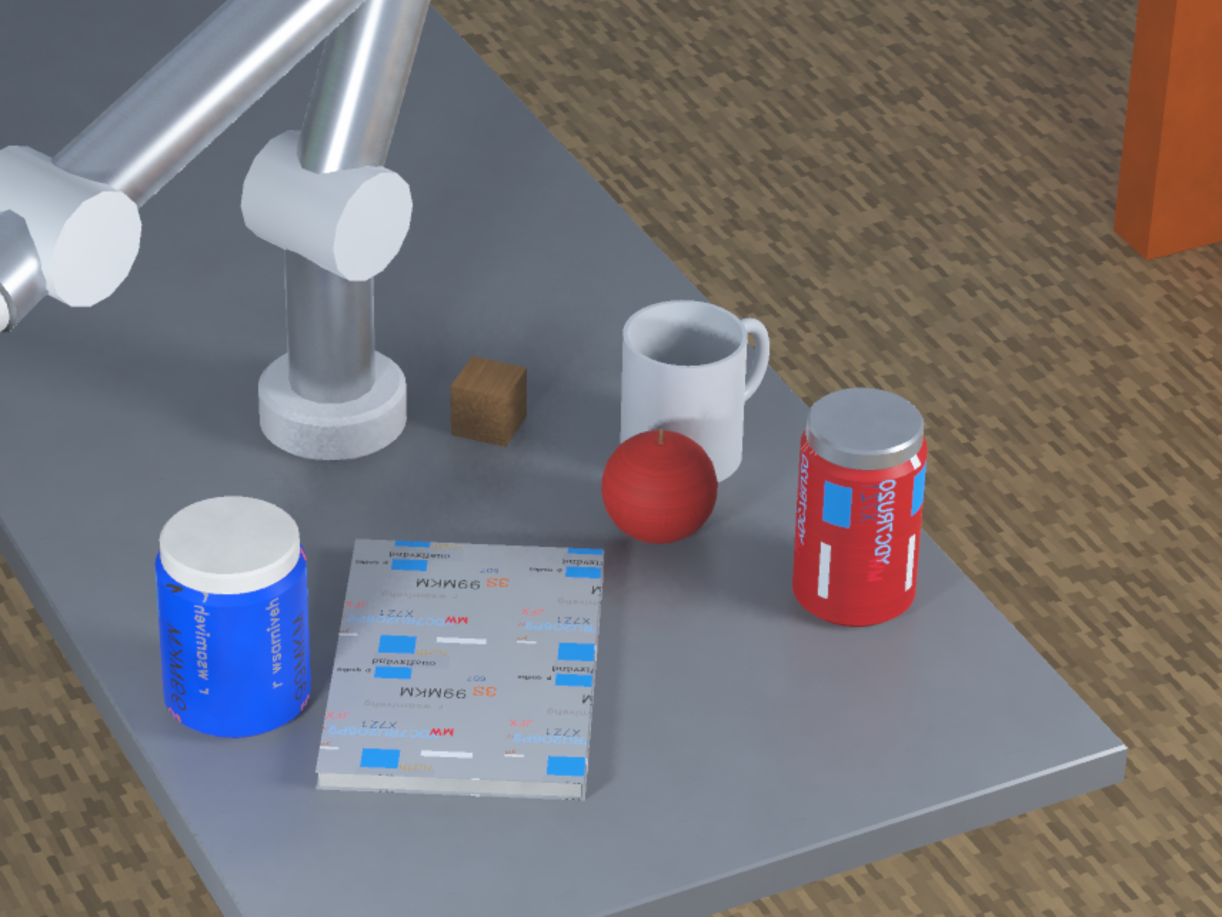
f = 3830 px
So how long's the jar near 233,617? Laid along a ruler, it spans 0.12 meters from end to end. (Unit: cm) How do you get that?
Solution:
True size ~ 12.0 cm (as stated)
Answer: 12.0 cm
